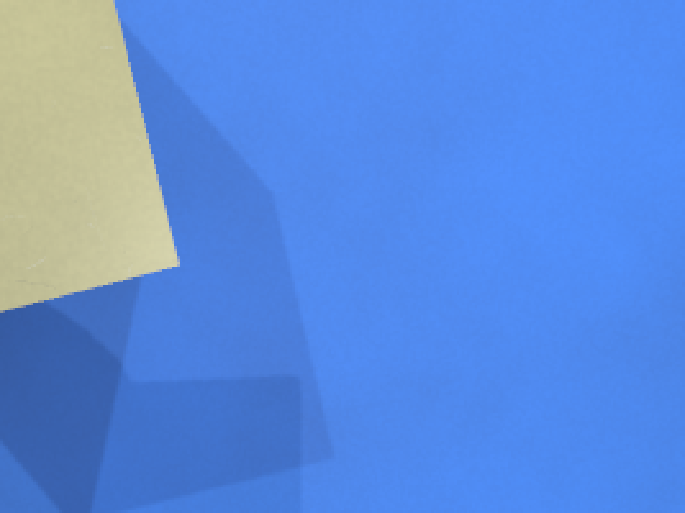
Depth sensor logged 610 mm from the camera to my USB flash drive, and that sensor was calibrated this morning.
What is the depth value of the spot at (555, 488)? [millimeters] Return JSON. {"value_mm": 179}
